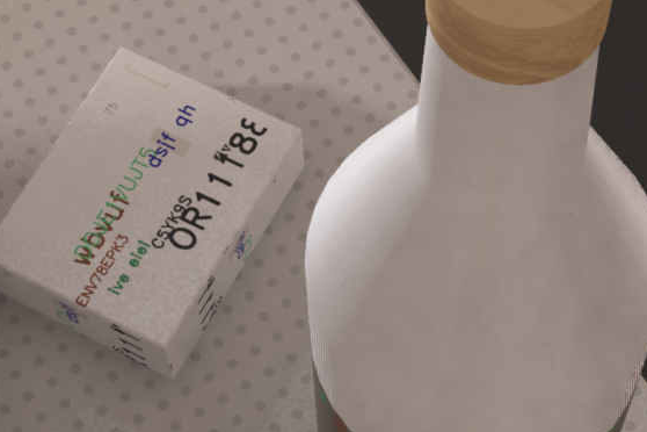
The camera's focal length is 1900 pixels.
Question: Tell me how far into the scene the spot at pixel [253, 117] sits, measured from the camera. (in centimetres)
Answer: About 59.8 centimetres.

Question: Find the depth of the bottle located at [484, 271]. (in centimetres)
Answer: About 35.4 centimetres.

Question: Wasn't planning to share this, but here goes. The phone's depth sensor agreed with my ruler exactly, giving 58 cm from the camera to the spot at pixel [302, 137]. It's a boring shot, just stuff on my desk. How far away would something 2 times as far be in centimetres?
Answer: 116 centimetres.

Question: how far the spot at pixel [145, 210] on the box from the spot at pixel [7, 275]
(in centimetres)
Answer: About 4.5 centimetres.

